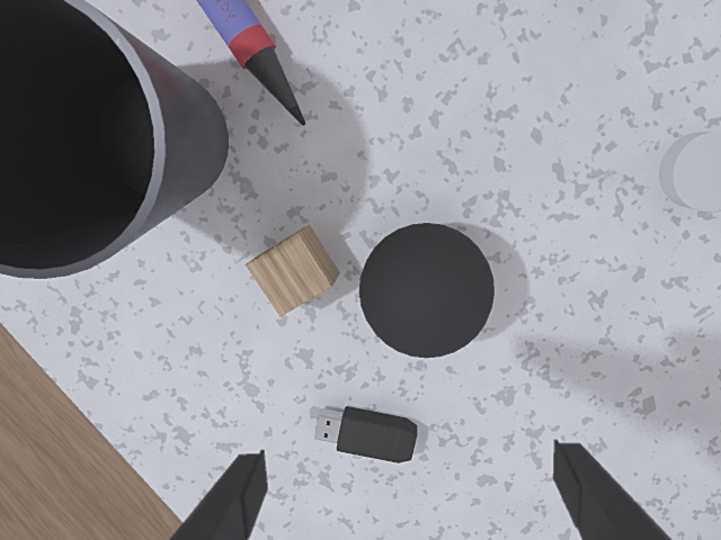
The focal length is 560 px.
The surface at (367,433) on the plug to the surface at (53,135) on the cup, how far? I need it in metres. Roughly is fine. 0.19 metres
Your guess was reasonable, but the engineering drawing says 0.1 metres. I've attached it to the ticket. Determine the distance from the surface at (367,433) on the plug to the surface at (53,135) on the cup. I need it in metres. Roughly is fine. 0.1 metres
